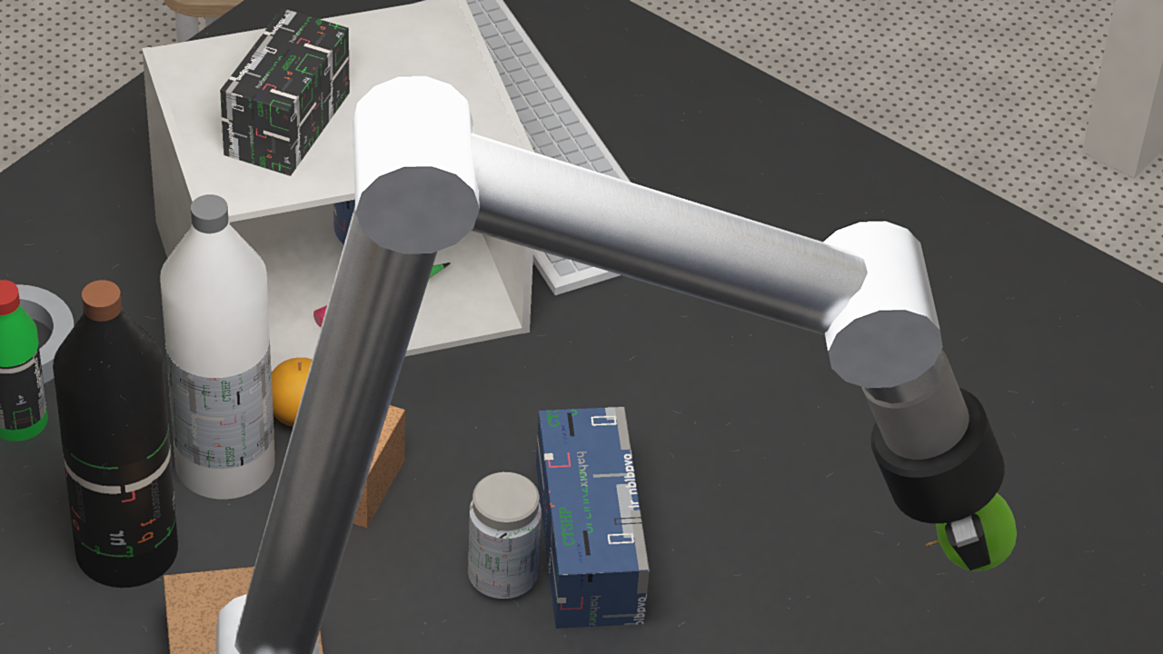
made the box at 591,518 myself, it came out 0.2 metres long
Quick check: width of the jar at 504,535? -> 0.06 metres
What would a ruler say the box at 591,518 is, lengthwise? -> 0.2 metres
